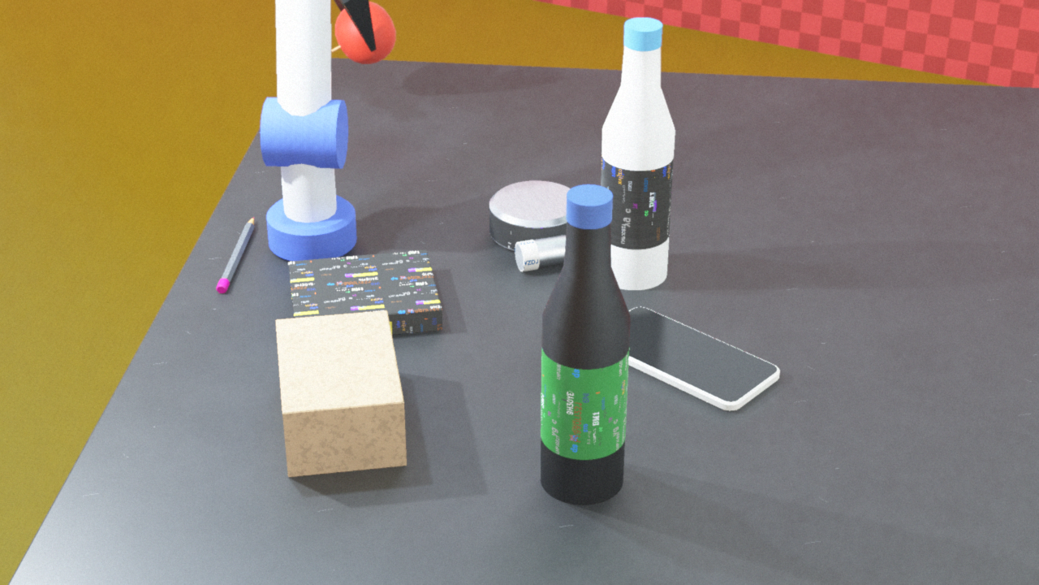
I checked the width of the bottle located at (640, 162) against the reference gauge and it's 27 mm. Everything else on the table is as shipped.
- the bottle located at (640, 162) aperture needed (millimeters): 27
